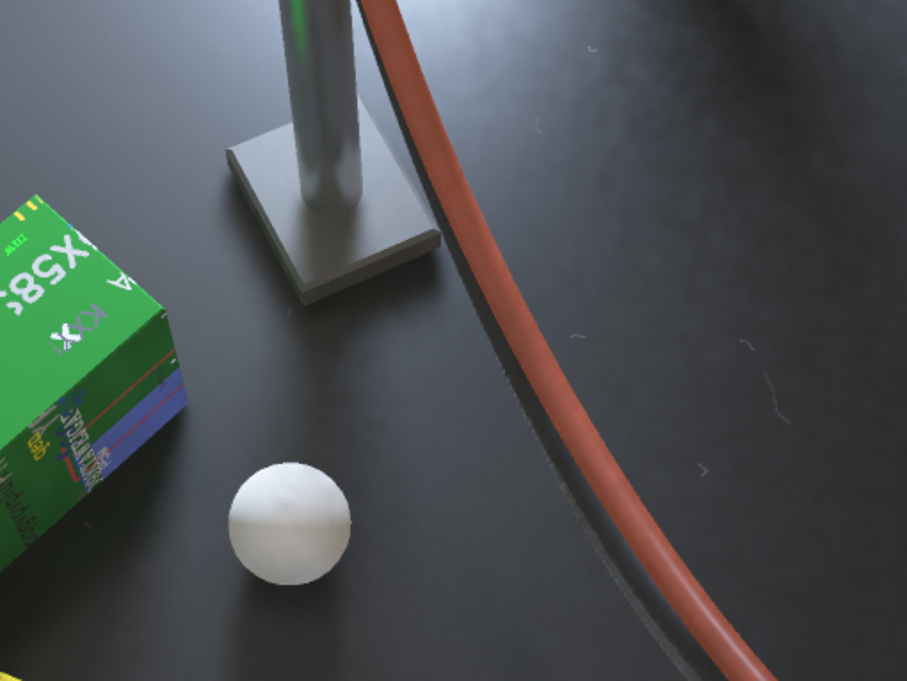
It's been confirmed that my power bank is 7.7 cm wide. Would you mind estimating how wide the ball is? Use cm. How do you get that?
Depth ≈ 76.6 cm
Opposite edges: (247, 567), (331, 482)
Span in the image = √((331 − 247)² + (567 − 482)²) = 120 px
Focal length ≈ 2220 px
True span = depth × span in the image / focal length = 76.6 × 120 / 2220 = 4.1 cm
